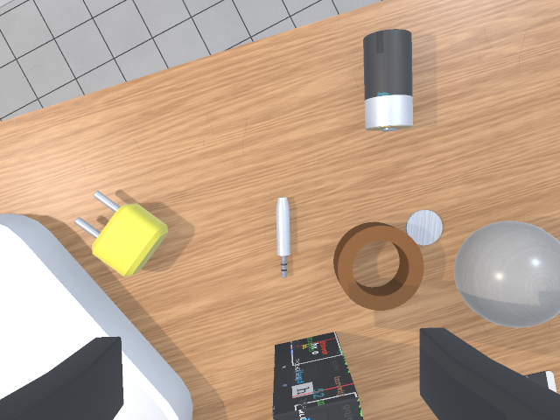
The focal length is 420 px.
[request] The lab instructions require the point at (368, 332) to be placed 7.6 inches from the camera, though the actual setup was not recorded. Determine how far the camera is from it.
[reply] 10.2 inches
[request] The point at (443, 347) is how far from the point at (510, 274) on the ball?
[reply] 4.1 inches
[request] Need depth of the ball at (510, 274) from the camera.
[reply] 7.9 inches
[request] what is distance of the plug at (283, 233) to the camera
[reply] 9.7 inches
